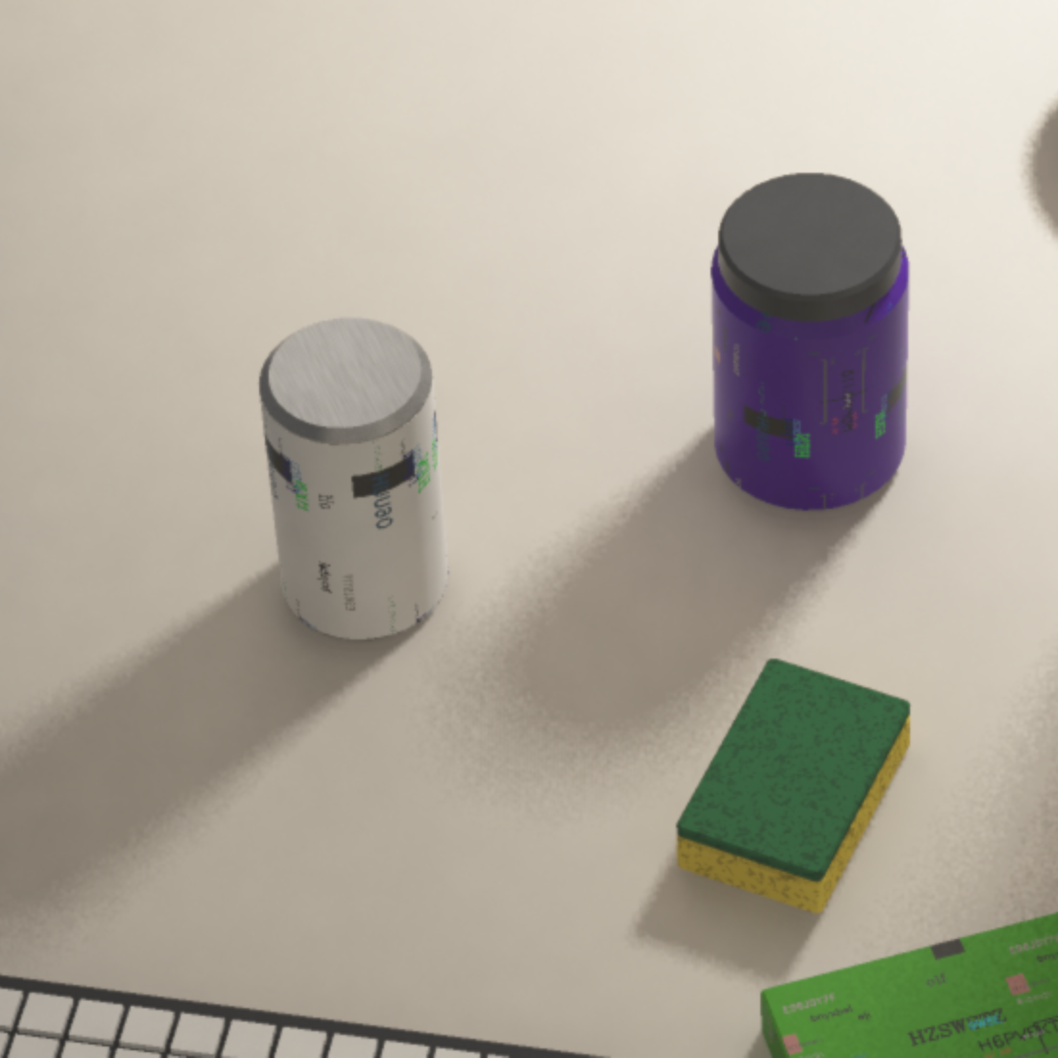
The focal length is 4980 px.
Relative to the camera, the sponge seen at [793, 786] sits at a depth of 1.88 metres.
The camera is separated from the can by 1.89 metres.
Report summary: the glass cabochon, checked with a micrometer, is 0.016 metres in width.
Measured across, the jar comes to 0.08 metres.
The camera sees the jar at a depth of 1.93 metres.
